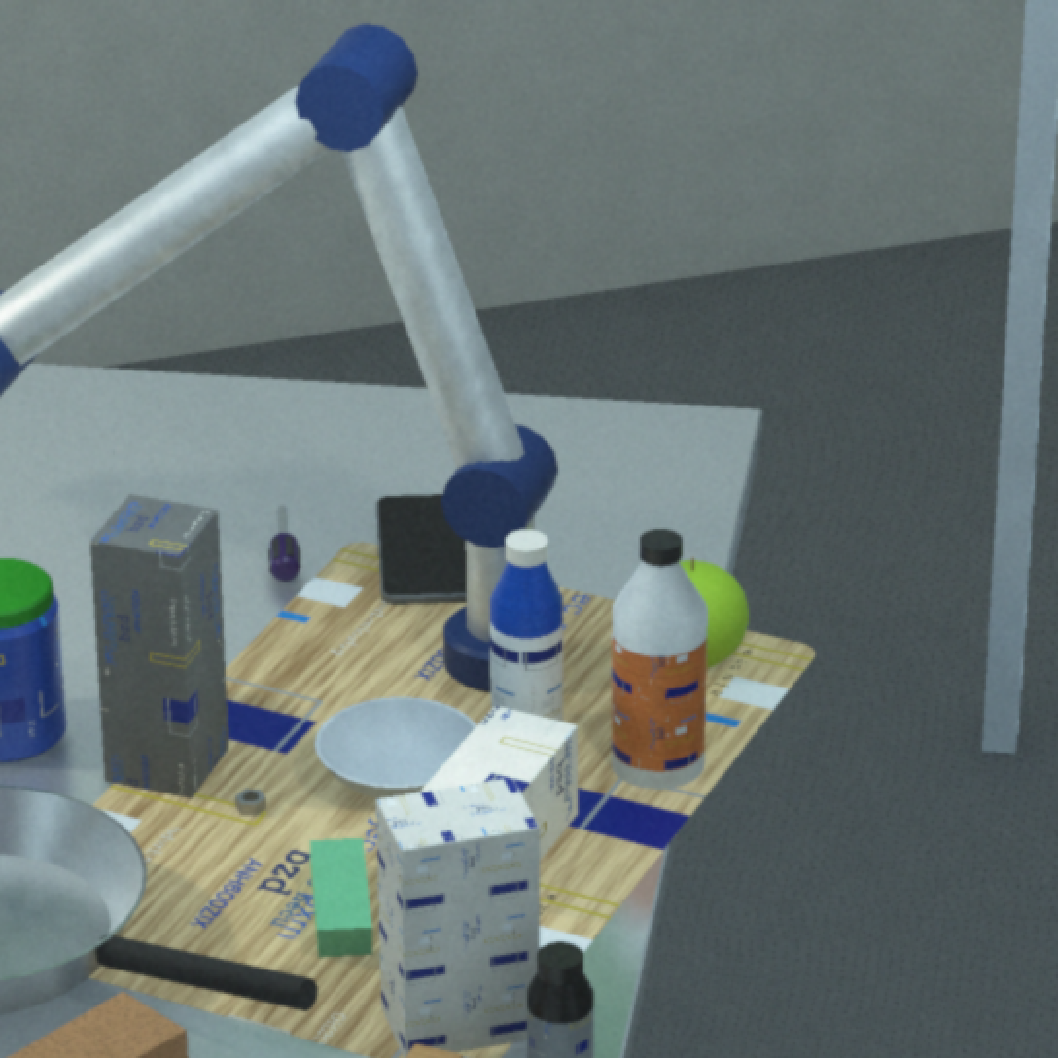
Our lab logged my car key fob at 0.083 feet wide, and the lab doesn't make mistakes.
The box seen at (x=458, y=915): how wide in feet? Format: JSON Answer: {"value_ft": 0.3}
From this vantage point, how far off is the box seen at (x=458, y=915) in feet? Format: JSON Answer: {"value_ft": 9.9}
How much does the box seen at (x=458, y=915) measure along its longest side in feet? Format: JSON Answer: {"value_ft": 0.6}
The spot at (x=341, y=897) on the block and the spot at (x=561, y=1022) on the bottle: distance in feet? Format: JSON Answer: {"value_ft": 0.8}
